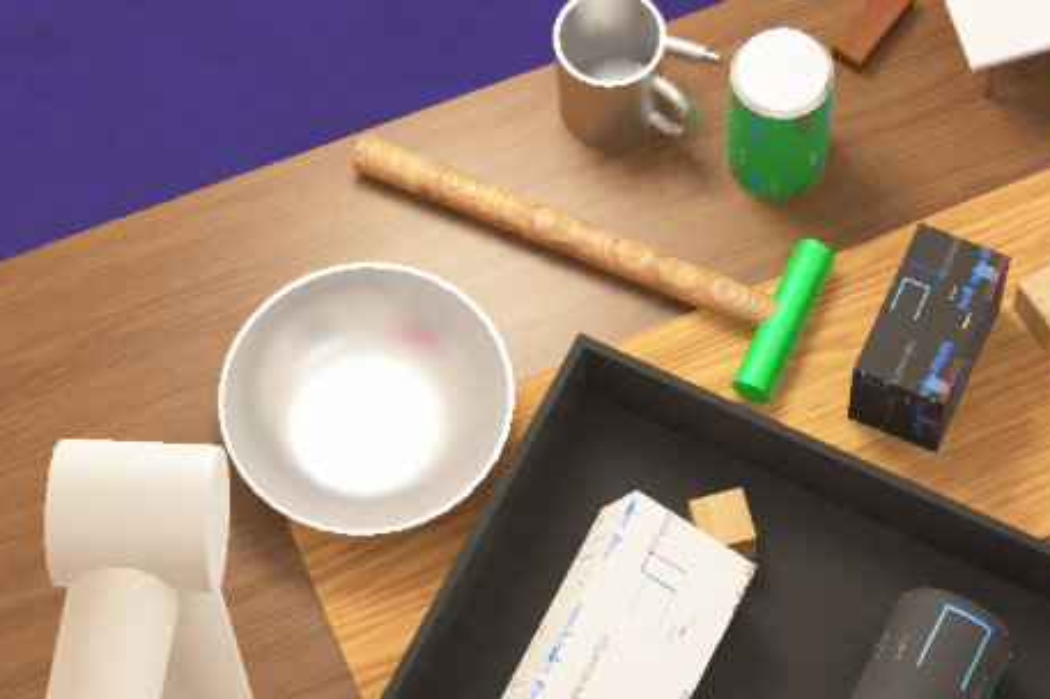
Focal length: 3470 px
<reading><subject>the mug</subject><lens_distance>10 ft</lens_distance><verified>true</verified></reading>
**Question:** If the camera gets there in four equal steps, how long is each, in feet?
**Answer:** 2.5

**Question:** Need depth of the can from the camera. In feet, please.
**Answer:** 9.4

